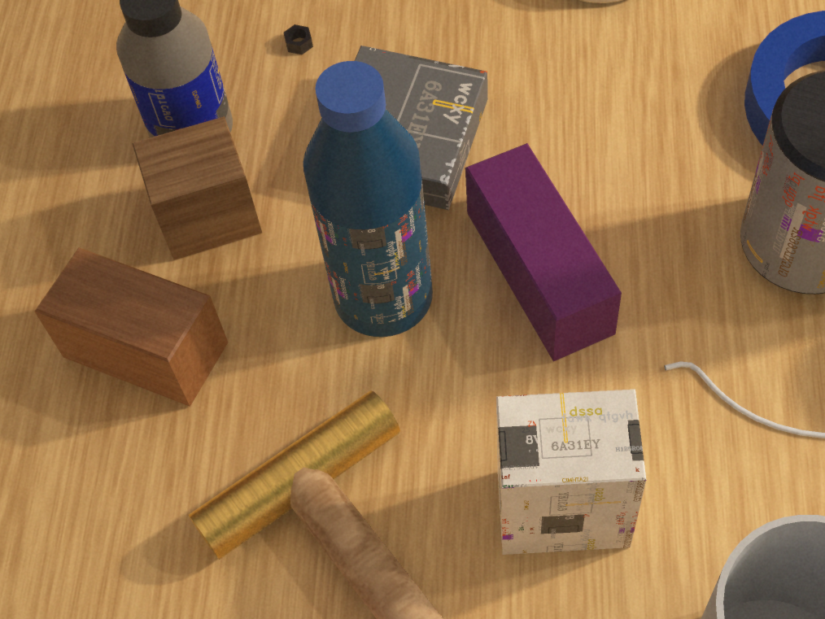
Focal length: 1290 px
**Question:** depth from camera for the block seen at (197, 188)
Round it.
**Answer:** Roughly 69 centimeters.

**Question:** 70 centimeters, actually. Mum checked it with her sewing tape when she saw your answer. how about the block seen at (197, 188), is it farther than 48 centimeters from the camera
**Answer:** Yes.

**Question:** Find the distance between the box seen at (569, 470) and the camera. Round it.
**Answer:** Roughly 58 centimeters.

